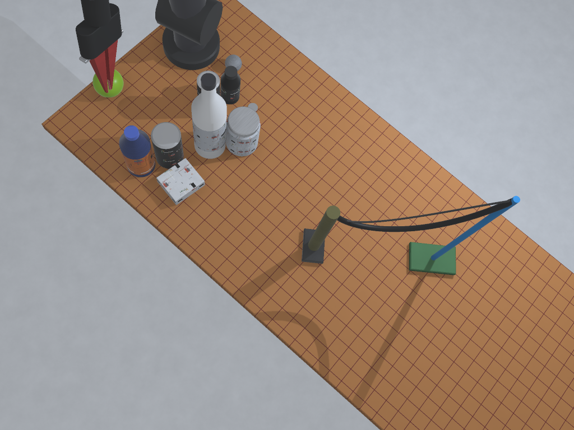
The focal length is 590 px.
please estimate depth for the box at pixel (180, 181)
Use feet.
About 4.5 feet
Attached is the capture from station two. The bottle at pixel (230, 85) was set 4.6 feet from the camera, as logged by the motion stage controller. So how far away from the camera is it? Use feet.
4.6 feet
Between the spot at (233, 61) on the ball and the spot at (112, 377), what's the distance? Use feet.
About 3.7 feet
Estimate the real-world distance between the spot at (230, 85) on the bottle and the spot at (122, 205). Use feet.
About 2.9 feet
